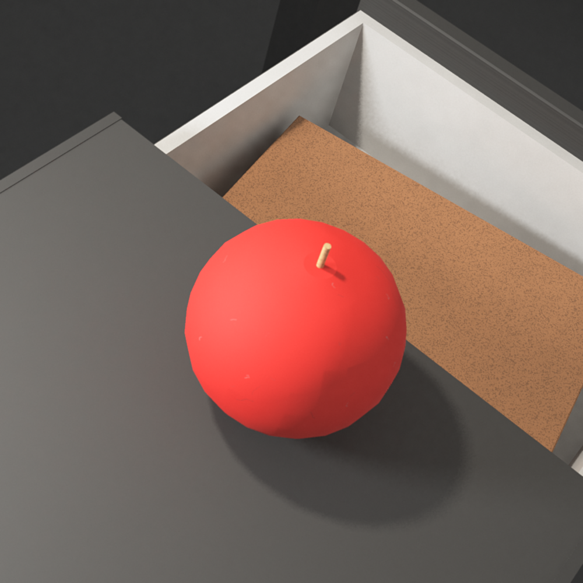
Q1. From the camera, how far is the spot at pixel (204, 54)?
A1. 2.269m.

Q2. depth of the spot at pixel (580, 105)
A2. 2.453m.

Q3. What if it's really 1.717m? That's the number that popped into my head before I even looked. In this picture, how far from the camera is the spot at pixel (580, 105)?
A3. 2.453m.

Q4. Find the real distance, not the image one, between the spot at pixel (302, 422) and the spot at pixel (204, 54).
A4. 2.007m.

